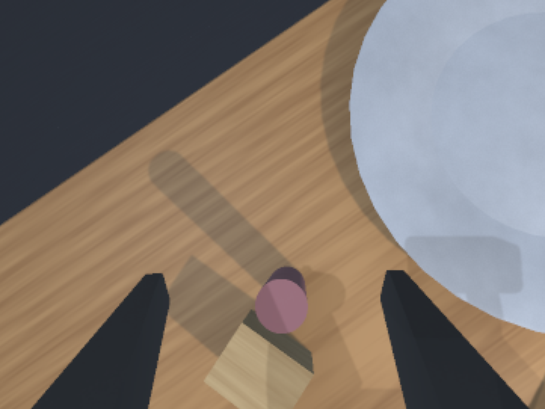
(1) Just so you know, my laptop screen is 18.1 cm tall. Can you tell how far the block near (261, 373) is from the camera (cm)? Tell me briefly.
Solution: Somewhere near 20.8 centimetres.
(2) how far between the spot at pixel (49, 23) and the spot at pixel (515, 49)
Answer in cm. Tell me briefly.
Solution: Just about 123.1 centimetres.
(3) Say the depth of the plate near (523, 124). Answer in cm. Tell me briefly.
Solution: Roughly 24.5 centimetres from the viewpoint.
